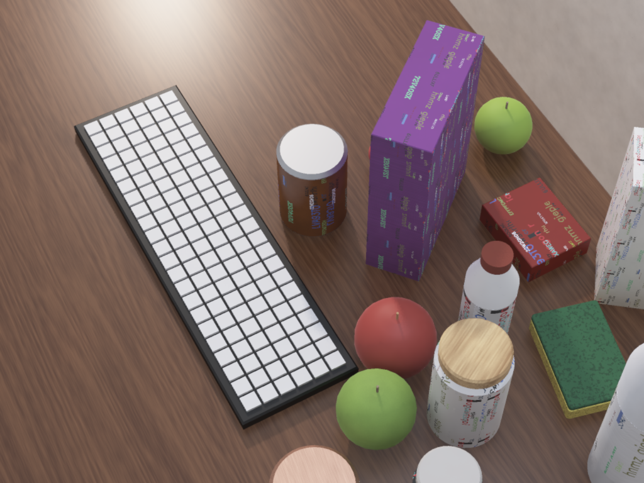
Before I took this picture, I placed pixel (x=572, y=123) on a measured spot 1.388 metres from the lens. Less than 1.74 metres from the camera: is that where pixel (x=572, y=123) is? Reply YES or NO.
YES
